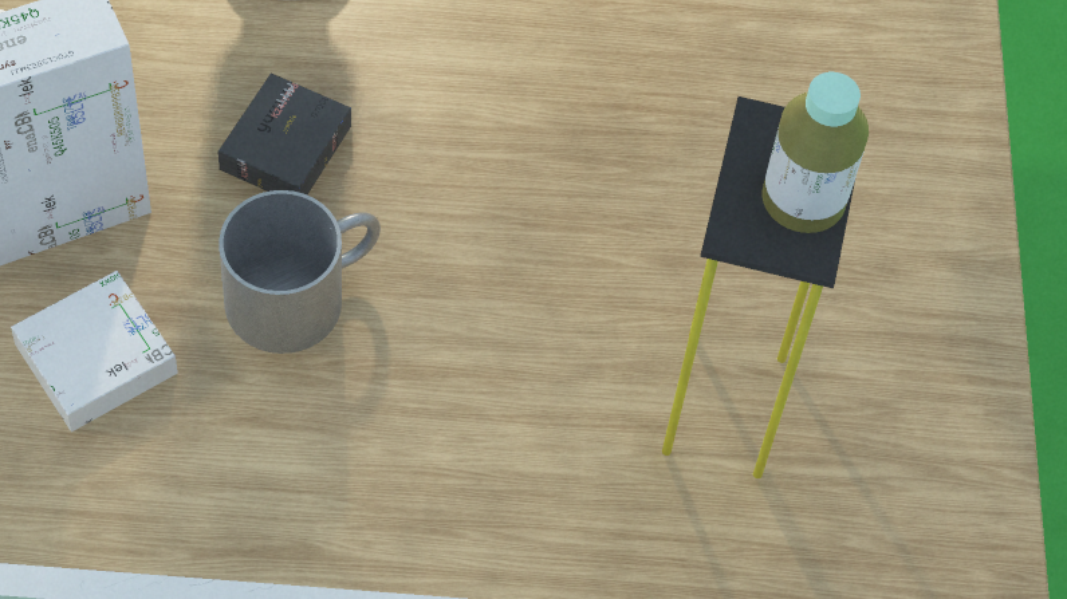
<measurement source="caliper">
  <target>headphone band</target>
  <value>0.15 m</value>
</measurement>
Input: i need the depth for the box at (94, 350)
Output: 1.69 m.
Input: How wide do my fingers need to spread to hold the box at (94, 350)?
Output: 0.09 m.
